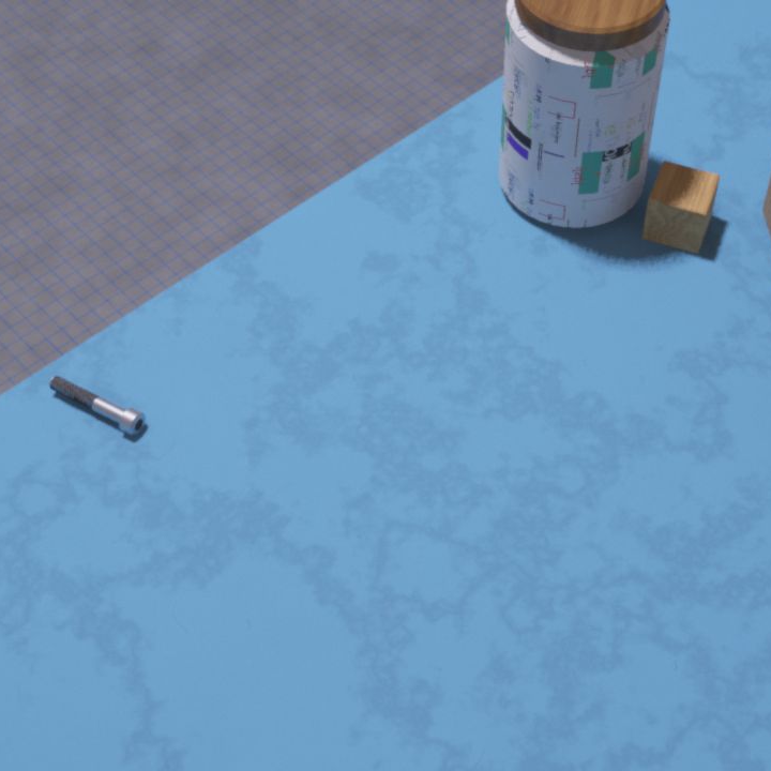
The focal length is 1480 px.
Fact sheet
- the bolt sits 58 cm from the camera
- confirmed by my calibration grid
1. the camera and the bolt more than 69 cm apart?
no
